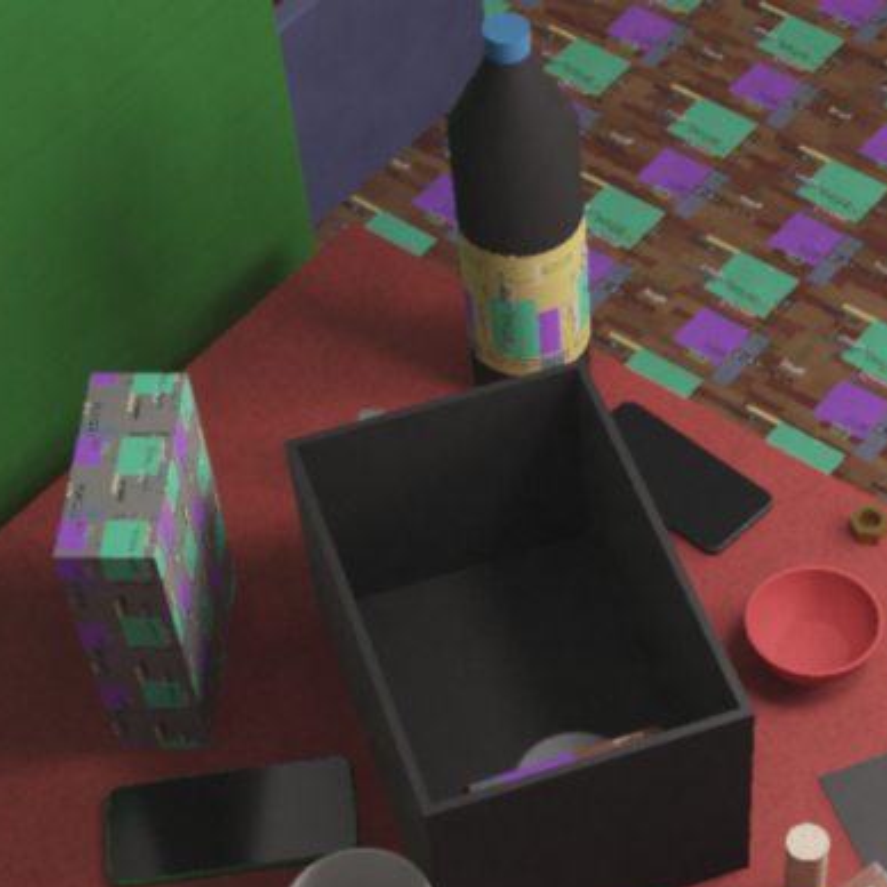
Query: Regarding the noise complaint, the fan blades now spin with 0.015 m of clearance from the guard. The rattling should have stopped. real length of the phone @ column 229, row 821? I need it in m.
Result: About 0.16 m.
